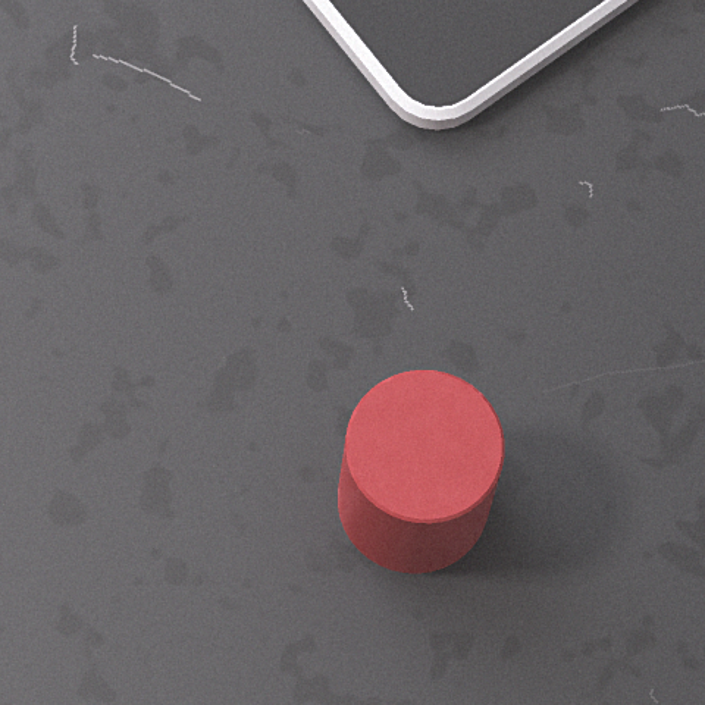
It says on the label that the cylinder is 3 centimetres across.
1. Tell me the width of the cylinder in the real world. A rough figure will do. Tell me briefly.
You said it's 3 centimetres.
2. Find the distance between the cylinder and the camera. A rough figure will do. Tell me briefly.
The depth is 73 centimetres.
